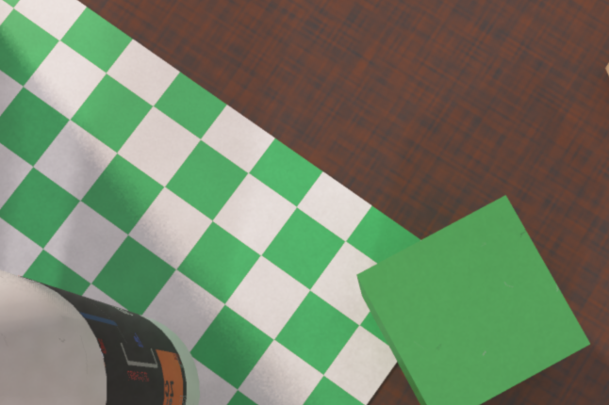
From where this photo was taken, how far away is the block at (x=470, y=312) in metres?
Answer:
About 0.186 m
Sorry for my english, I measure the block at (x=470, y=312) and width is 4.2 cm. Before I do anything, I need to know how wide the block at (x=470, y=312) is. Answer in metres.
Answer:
0.042 m
